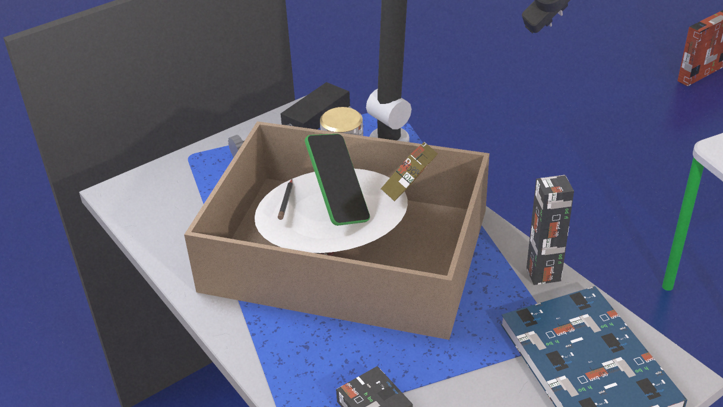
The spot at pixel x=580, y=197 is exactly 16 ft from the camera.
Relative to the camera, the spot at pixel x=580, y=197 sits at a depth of 16 ft.
